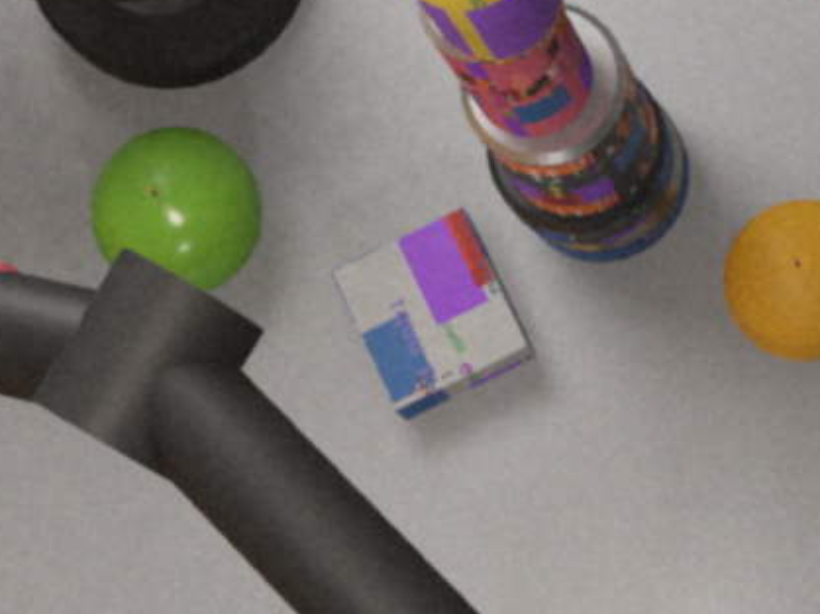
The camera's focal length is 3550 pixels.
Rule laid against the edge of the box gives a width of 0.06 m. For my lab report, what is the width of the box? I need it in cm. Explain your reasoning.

Physical span = 6.0 cm (from the question)
So the width is 6.0 cm.
